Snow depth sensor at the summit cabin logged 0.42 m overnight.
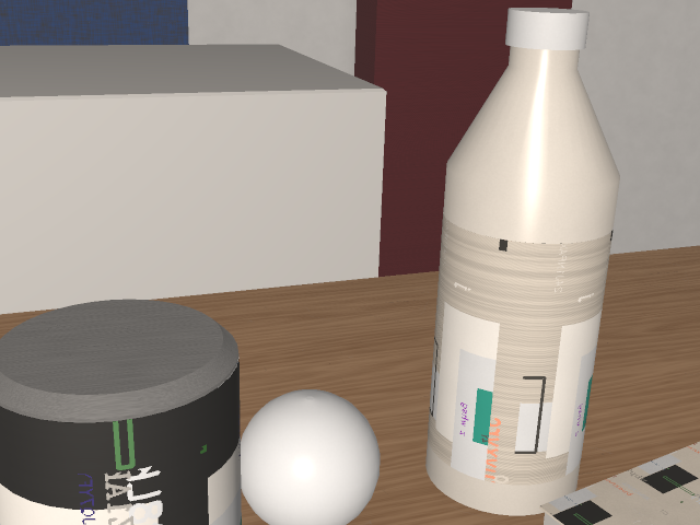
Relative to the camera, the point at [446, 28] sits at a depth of 2.75 m.
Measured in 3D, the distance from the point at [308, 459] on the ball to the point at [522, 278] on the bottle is 0.1 m.
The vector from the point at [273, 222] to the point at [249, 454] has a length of 0.9 m.
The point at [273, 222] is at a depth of 1.22 m.
